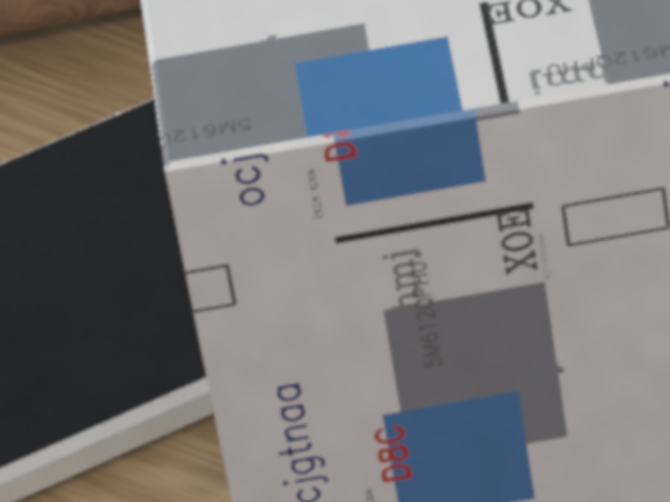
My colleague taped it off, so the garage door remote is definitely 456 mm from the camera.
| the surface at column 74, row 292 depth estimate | 1015 mm |
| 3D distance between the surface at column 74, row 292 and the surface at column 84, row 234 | 15 mm |
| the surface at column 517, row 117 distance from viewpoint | 753 mm |
